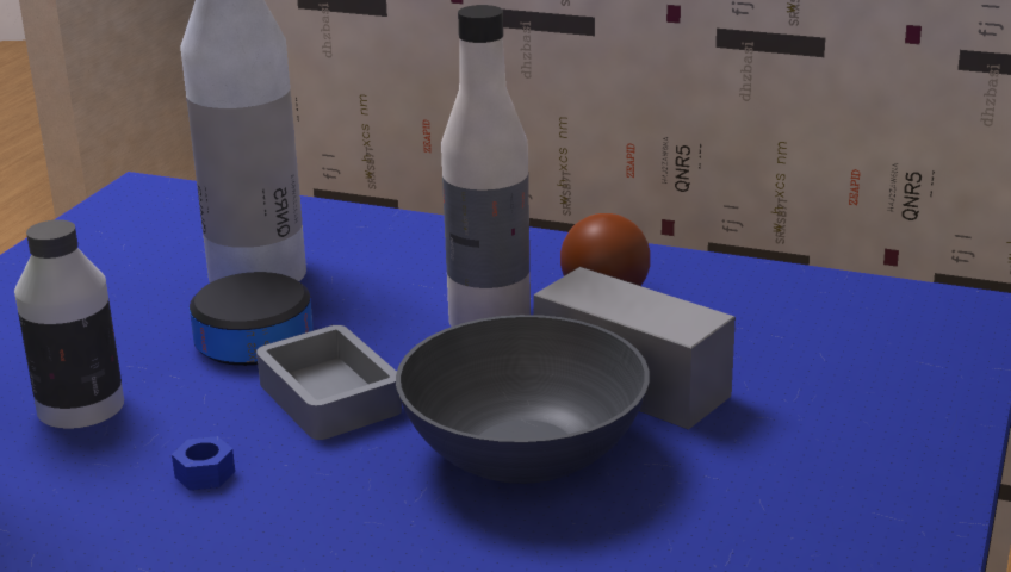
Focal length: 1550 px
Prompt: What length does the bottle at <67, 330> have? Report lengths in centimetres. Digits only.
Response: 13.6

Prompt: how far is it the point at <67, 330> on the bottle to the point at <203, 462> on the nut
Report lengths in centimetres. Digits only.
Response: 12.9

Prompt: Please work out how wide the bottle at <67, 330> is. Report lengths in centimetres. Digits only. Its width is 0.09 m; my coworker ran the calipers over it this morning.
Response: 9

